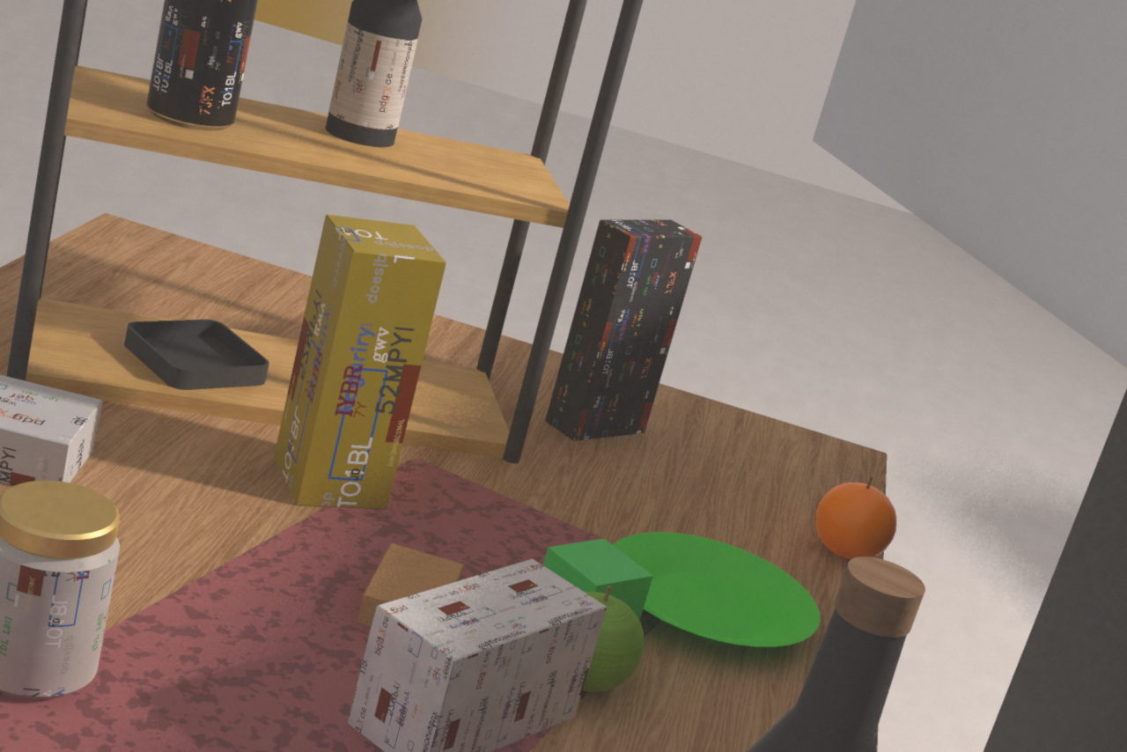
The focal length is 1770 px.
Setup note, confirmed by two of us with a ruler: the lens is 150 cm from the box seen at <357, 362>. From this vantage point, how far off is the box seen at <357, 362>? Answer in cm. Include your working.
Depth = 150.0 cm (given)
No estimate is needed, so the answer is 150.0 cm.
